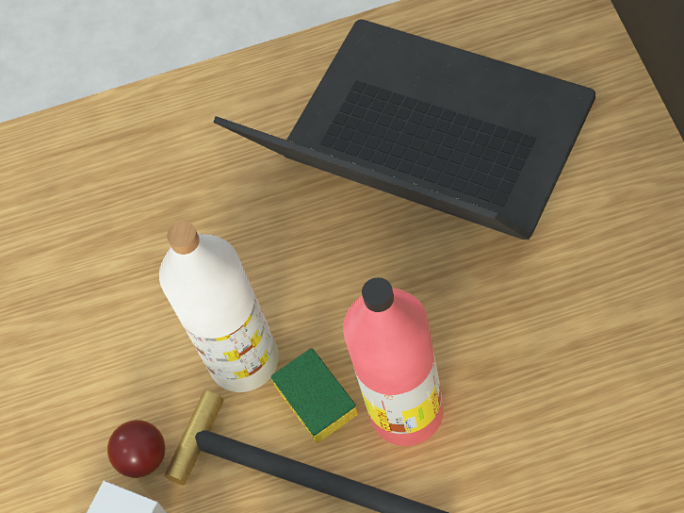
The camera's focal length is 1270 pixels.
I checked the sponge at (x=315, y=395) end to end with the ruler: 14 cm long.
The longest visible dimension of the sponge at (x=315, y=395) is 14 cm.
